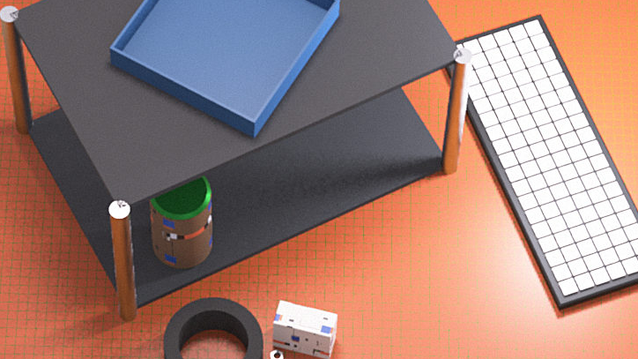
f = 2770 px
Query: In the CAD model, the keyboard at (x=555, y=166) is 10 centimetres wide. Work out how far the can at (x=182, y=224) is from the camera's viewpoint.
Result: roughly 225 centimetres
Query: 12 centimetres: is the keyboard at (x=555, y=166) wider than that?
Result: no
